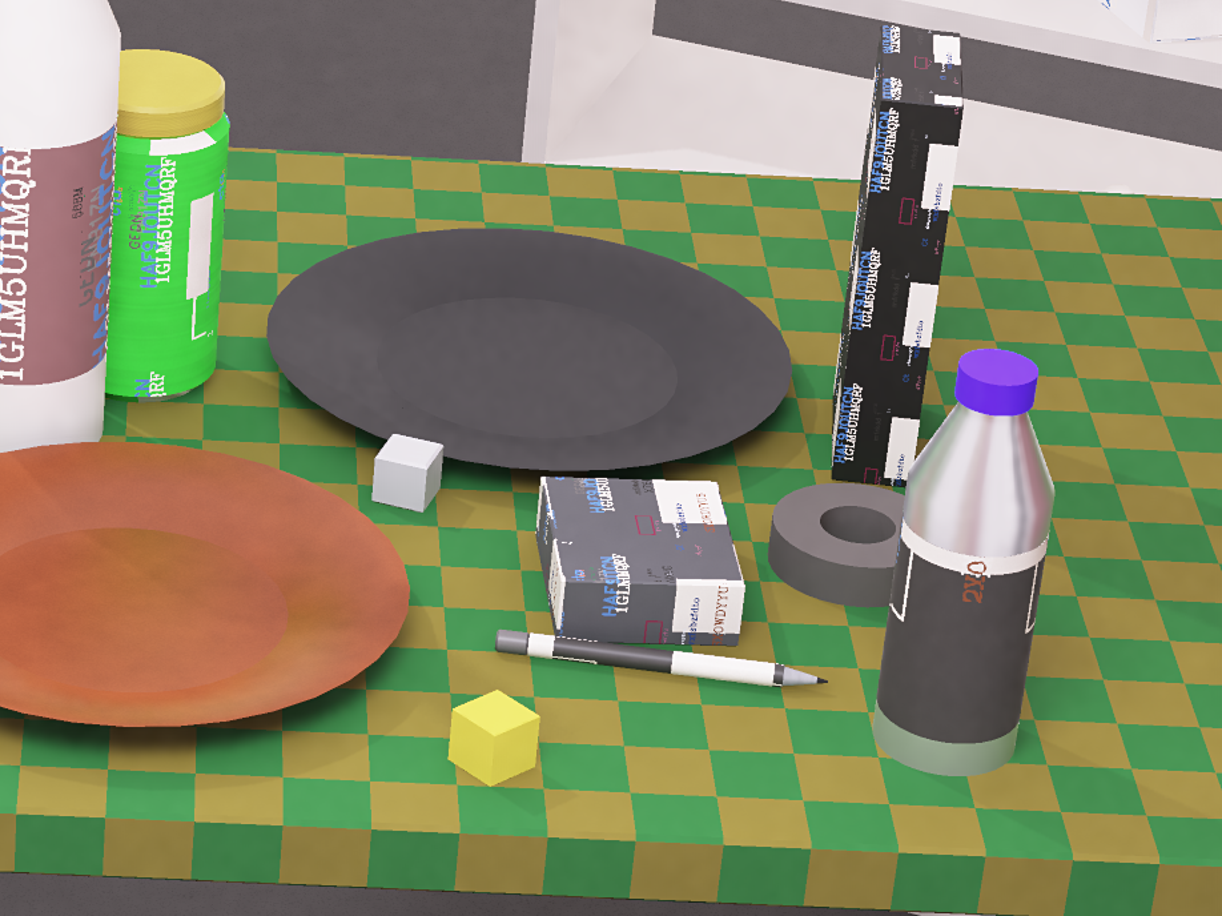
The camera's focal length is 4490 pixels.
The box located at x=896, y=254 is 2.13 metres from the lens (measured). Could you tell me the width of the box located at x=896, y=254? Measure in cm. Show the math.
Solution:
Depth = 213.0 cm, as given
Edges: (853, 250), (941, 262)
Apparent size = √((941 - 853)² + (262 - 250)²) = 89 px
Real size = depth · apparent size / focal length = 213.0 · 89 / 4490 = 4.2 cm
